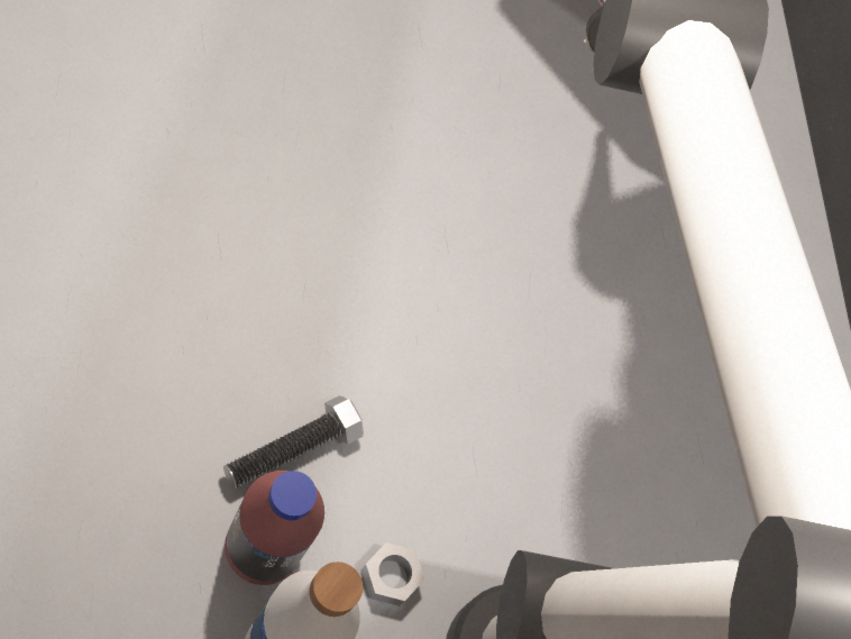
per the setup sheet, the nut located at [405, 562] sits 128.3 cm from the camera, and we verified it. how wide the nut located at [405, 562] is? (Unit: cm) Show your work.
Depth: about 128.3 cm, as given
Opposite edges: (370, 597), (414, 551)
Size in the image = sqrt((414 - 370)^2 + (597 - 551)^2) = 64 px
Focal length: about 1770 px
Physical size = depth * size in the image / focal length = 128.3 * 64 / 1770 = 4.6 cm
